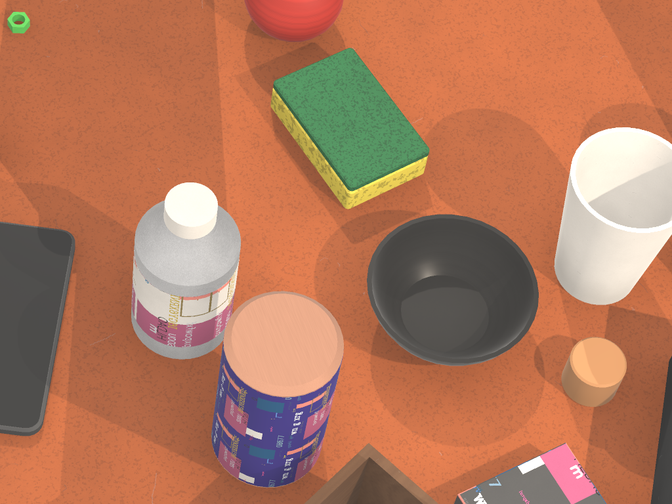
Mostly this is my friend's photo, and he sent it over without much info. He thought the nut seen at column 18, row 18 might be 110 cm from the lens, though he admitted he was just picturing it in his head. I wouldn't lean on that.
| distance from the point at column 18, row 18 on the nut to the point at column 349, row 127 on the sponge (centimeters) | 24 |
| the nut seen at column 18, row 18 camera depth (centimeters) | 132 |
